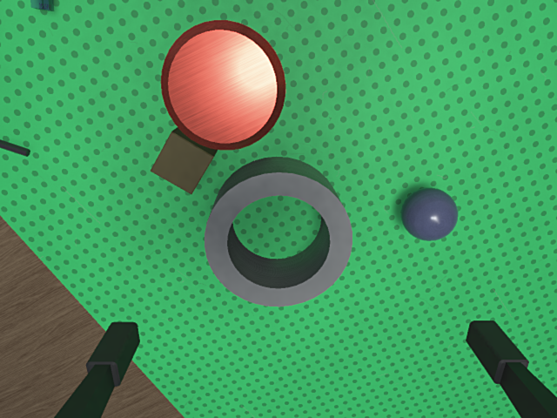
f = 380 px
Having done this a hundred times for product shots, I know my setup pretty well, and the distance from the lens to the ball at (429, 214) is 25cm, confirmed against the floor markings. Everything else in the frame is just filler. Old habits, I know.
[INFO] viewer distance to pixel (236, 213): 24cm.
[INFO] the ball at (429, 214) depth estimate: 25cm.
